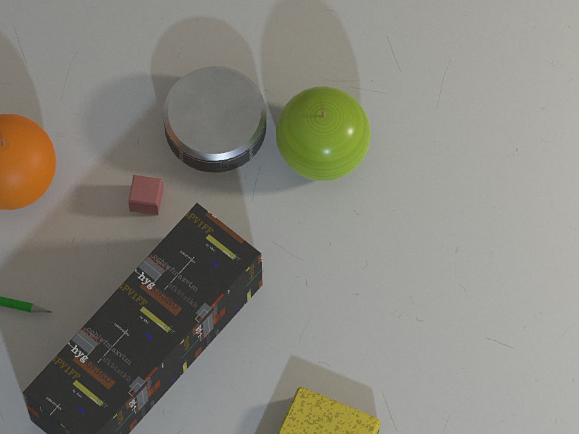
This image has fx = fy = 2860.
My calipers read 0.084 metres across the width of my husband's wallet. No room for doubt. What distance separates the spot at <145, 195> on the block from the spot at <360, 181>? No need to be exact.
0.2 metres.

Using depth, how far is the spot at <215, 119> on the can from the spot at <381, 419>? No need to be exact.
0.3 metres.

